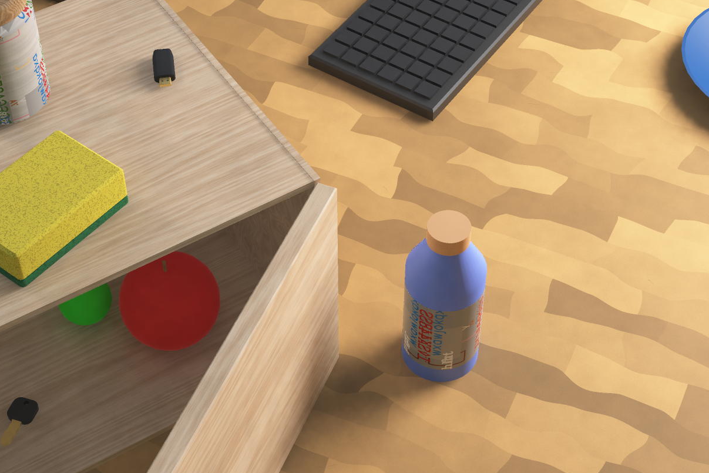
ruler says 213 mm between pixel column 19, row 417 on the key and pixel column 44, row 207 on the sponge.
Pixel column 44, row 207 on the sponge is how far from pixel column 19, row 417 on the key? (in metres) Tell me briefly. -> Straight line: 0.213 meters.
